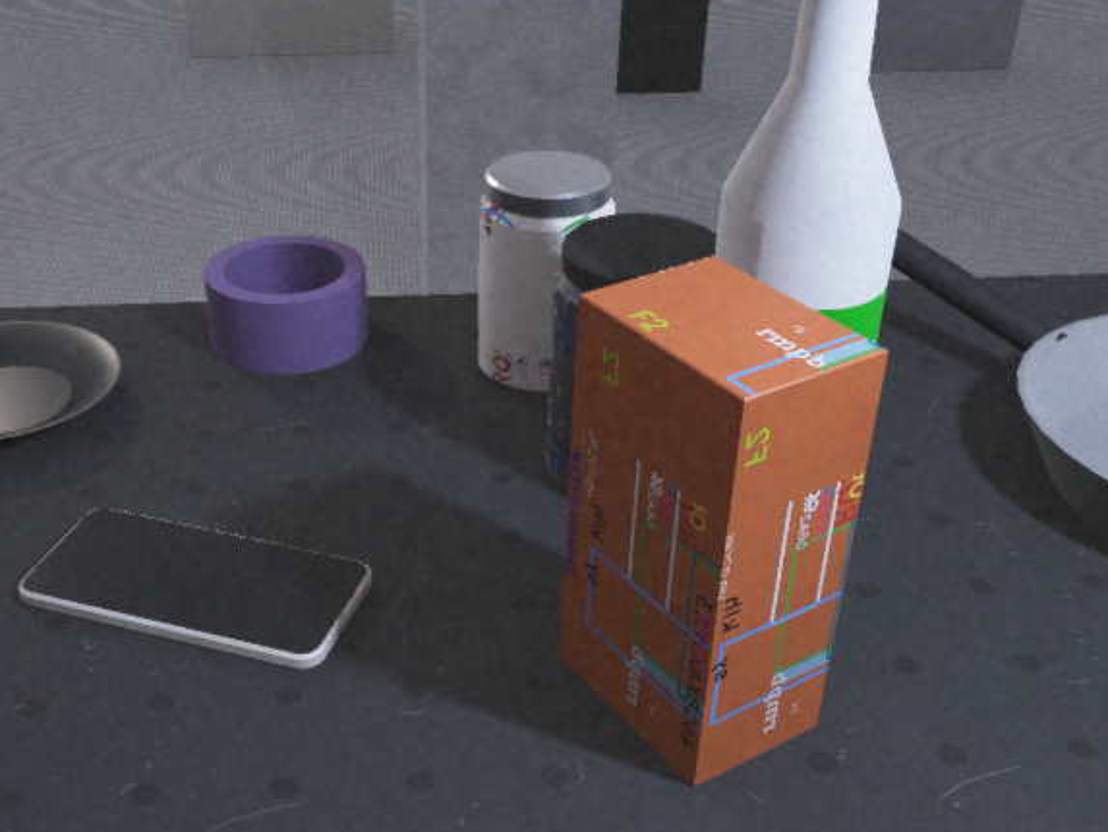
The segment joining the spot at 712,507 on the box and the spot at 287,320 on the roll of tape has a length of 399 millimetres.
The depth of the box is 496 millimetres.
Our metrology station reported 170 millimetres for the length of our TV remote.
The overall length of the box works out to 197 millimetres.
